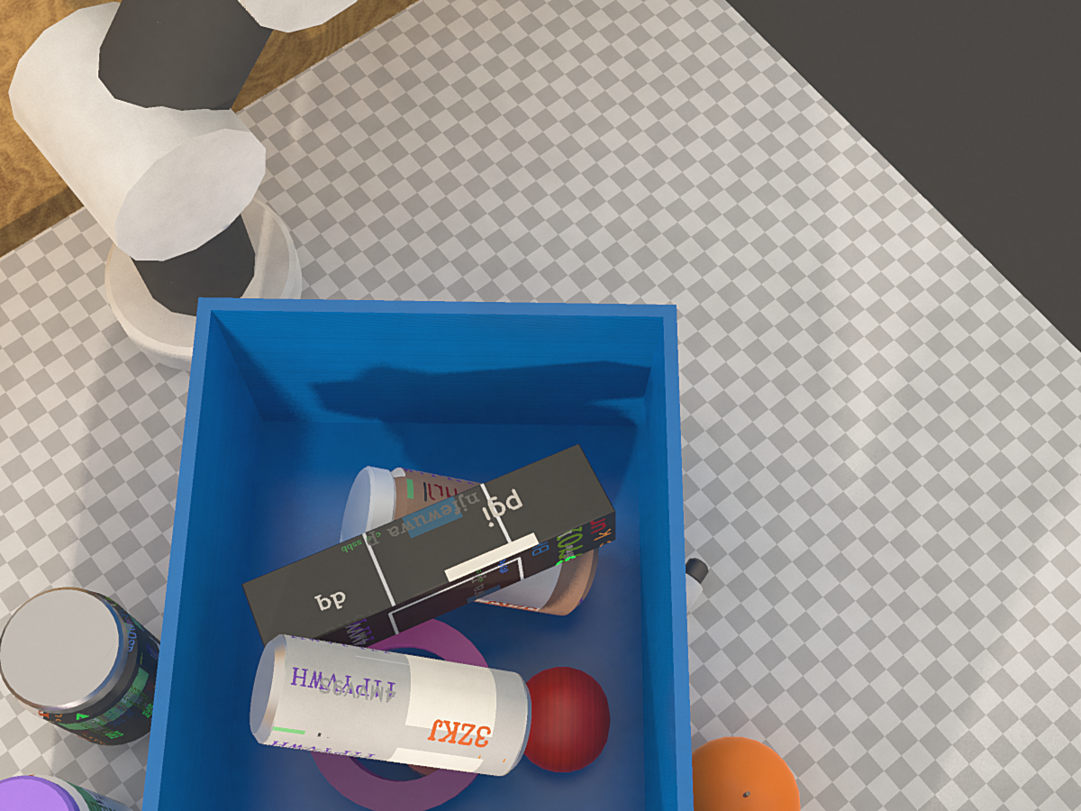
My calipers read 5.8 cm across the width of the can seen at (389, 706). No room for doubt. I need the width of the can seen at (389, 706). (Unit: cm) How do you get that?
True size = 5.8 cm (your figure)
So the width is 5.8 cm.
